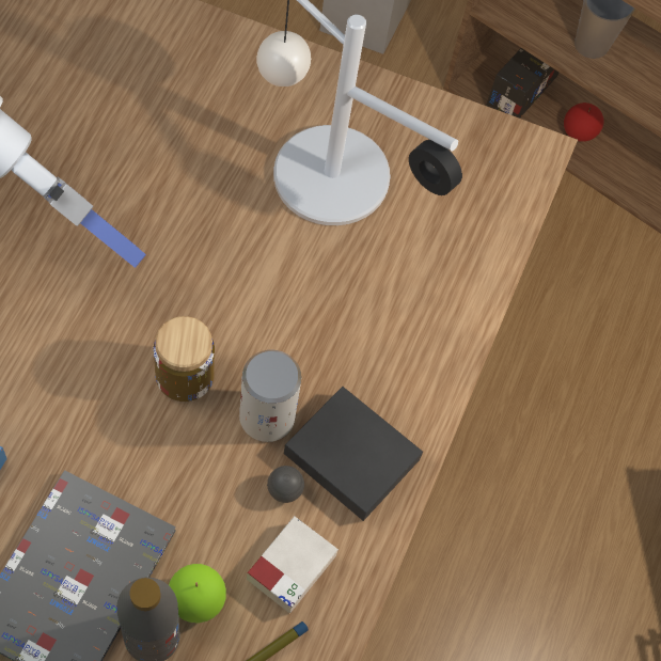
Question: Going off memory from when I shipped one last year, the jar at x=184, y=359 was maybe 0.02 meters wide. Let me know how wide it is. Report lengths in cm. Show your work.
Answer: Distance from the camera ~ 143.9 cm
Endpoints: (154, 358), (214, 358)
Size in pixels = 214 - 154 = 60 px
Focal length ~ 1250 px
Physical size = distance from the camera * size in pixels / focal length = 143.9 * 60 / 1250 = 6.9 cm
